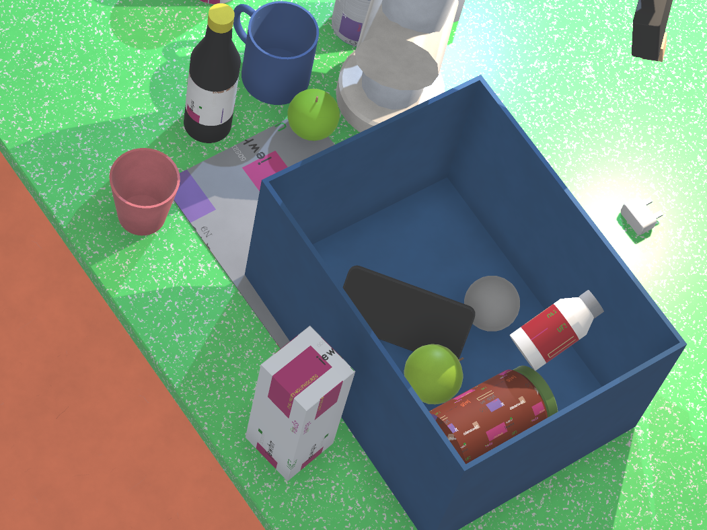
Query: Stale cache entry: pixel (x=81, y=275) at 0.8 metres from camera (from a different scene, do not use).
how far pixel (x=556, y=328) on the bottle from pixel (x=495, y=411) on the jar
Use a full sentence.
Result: Taking depth into account, pixel (x=556, y=328) on the bottle and pixel (x=495, y=411) on the jar are 0.1 metres apart.
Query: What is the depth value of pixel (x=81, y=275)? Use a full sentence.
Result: The depth of pixel (x=81, y=275) is 3.3 metres.
